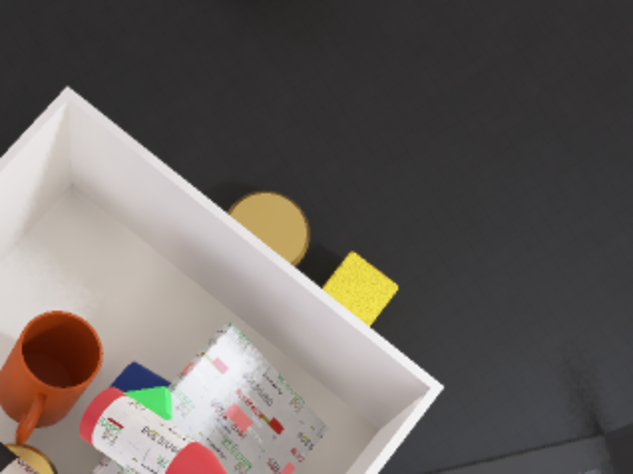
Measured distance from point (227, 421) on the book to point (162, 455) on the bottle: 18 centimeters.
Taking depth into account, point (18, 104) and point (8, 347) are 33.4 centimeters apart.
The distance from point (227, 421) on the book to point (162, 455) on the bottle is 18 centimeters.
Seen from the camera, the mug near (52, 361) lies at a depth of 179.6 centimeters.
